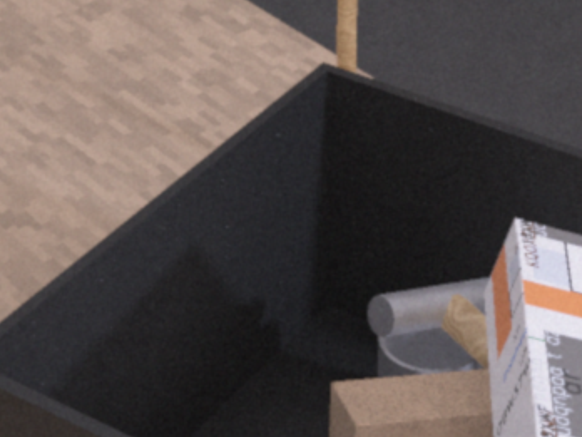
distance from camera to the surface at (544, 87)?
285.5 cm
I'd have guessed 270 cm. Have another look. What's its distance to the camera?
285.5 cm
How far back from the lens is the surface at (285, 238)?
133.2 cm
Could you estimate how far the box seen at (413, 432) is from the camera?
105.4 cm
